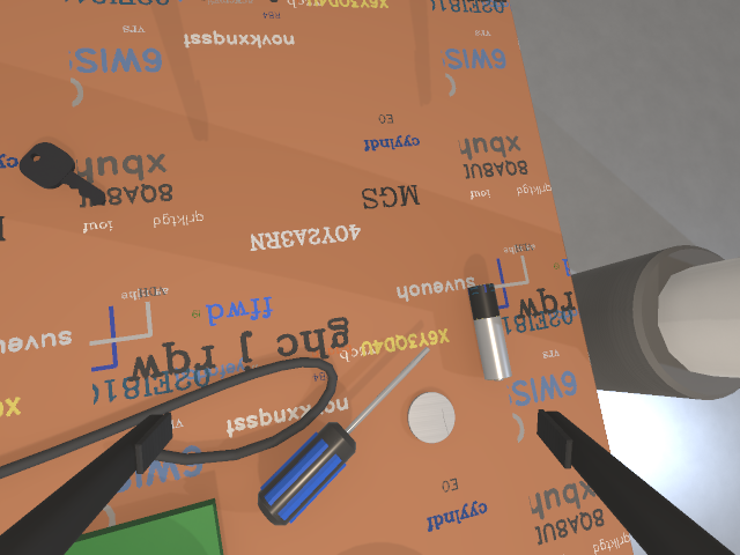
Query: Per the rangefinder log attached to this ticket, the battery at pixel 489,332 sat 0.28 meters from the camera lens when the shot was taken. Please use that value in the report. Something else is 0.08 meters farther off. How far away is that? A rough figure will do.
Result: It works out to 0.36 meters.
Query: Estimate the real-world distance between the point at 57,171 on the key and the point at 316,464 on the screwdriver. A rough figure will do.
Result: It comes to 0.22 meters.
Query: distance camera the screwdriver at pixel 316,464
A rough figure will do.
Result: The depth is 0.24 meters.
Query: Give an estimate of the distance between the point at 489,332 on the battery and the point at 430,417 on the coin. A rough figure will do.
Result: I get 0.06 meters.
